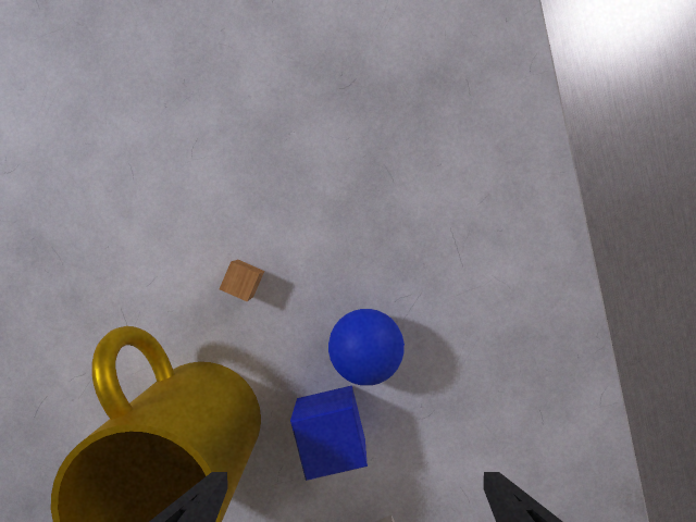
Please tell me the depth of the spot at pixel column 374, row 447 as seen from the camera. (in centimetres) ~28.5 cm
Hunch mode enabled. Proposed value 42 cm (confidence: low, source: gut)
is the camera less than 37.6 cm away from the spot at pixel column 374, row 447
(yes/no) yes
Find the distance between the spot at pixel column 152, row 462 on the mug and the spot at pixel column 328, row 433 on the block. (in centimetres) ~11.1 cm
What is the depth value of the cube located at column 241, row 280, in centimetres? ~26 cm
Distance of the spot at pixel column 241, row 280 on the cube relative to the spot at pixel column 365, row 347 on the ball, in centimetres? ~8.1 cm
